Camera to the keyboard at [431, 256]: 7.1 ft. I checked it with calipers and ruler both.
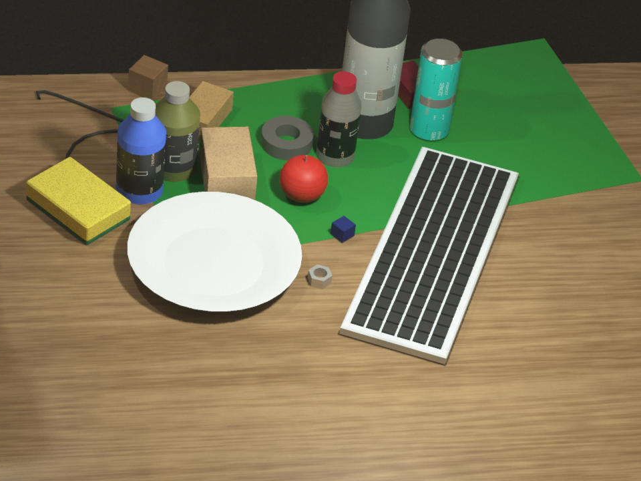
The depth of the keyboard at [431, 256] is 7.1 ft.
